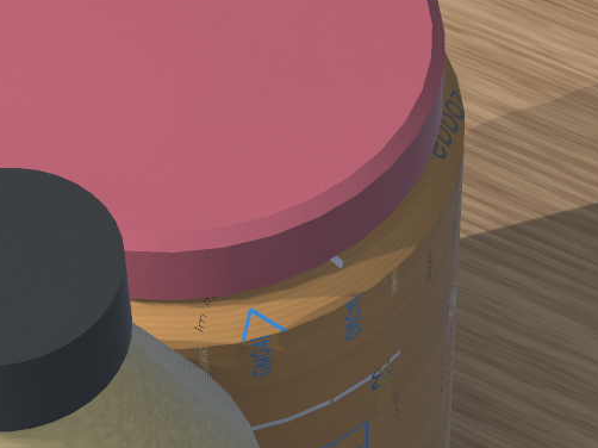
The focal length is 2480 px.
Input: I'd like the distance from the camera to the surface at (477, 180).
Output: 0.522 m
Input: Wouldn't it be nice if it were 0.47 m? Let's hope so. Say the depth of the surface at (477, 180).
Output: 0.522 m
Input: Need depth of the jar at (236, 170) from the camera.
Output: 0.358 m
